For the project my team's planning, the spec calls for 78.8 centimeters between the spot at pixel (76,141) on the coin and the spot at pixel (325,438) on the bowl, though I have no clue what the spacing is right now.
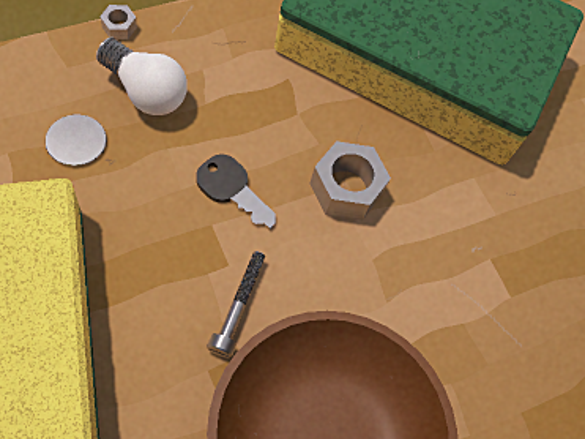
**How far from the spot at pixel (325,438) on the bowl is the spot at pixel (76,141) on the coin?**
14.6 centimeters.

